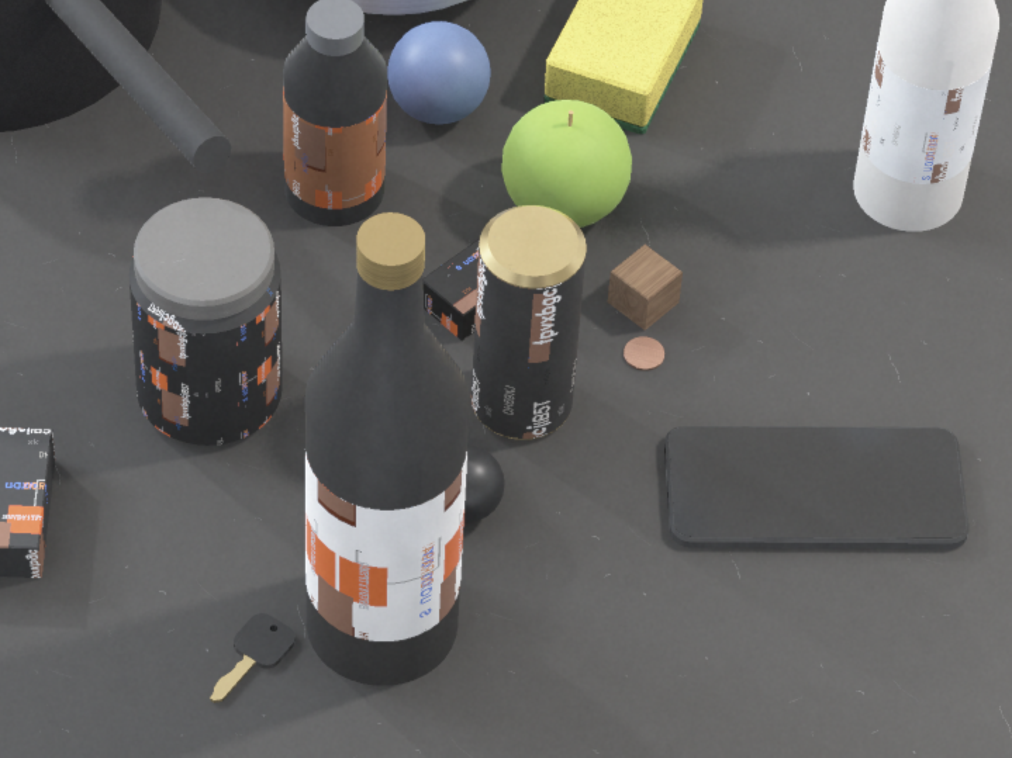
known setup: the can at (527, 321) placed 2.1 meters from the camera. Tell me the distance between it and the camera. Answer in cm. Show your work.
Depth = 210.0 cm (as stated)
So the depth is 210.0 cm.
